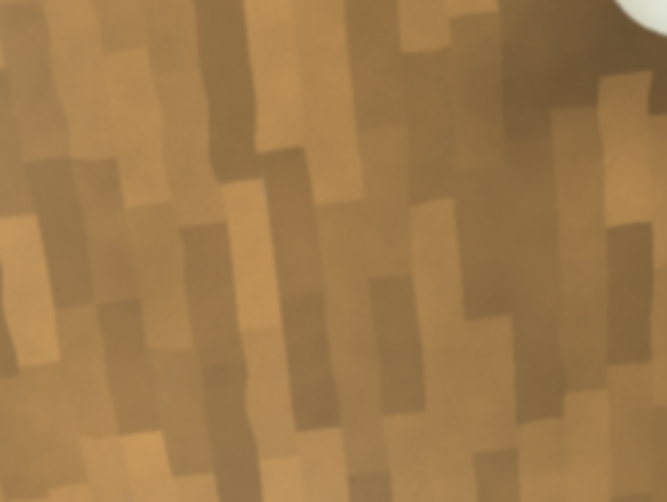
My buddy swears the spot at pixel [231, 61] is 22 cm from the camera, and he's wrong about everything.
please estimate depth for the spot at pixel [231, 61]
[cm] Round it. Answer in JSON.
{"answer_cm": 21}
